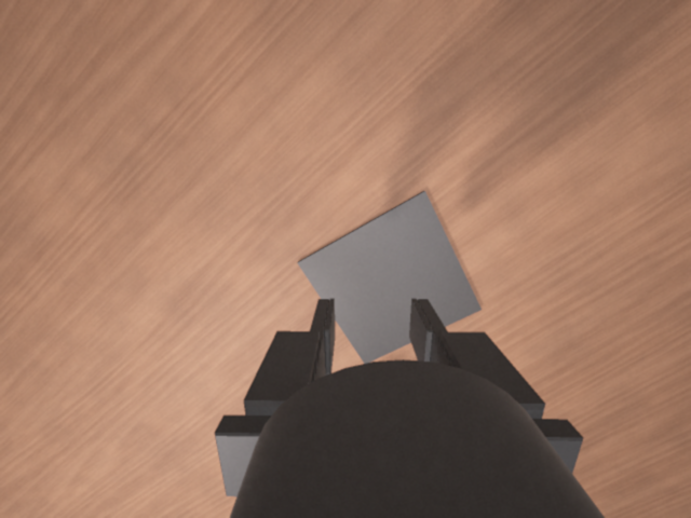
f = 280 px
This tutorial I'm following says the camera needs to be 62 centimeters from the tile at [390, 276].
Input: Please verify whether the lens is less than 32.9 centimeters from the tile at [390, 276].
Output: yep
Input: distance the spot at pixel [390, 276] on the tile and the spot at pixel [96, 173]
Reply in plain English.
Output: Between the spot at pixel [390, 276] on the tile and the spot at pixel [96, 173], the distance is 21 centimeters.
